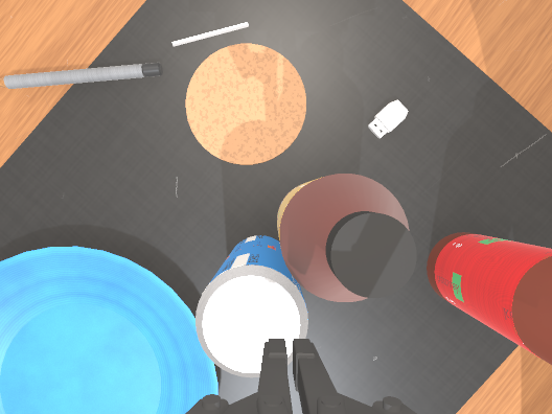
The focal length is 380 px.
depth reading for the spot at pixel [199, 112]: 11.7in.
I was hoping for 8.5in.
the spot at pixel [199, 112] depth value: 11.7in.
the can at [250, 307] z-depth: 6.8in.
